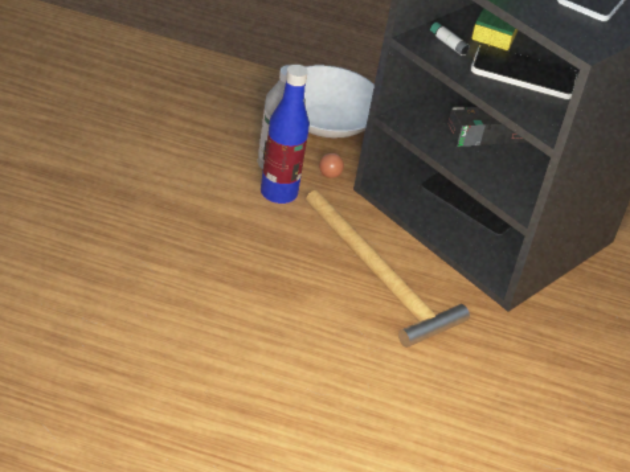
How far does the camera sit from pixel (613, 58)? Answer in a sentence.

Seen from the camera, pixel (613, 58) lies at a depth of 156 cm.

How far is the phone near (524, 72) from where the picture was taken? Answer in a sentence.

In camera coordinates, the phone near (524, 72) has a depth of 174 cm.

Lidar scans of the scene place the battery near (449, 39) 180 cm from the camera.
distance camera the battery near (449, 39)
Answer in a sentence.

Measured from the camera, the battery near (449, 39) is 180 cm away.

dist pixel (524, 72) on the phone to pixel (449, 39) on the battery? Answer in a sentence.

Measured in 3D, the distance from pixel (524, 72) on the phone to pixel (449, 39) on the battery is 12 cm.

